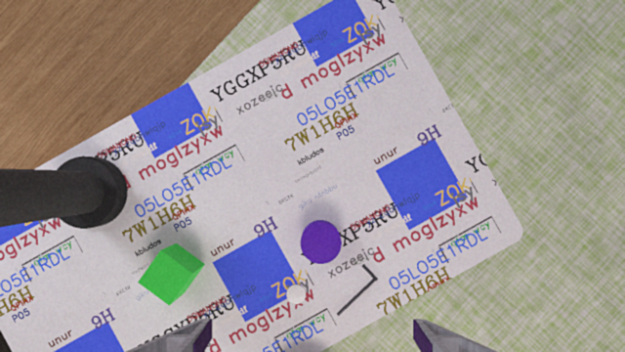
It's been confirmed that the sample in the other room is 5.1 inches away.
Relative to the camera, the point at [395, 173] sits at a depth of 17.9 inches.
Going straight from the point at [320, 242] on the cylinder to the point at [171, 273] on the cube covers 6.9 inches.
